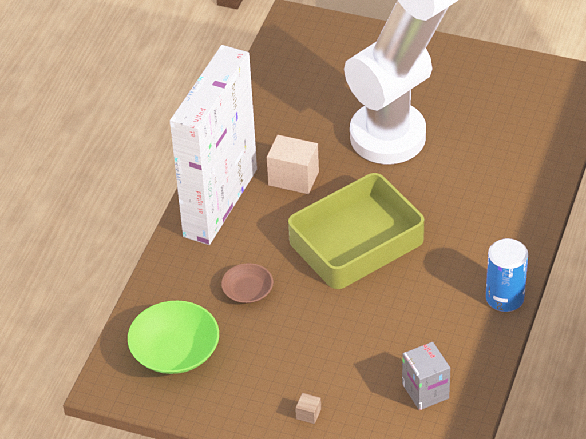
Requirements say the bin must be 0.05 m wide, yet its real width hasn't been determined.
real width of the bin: 0.21 m
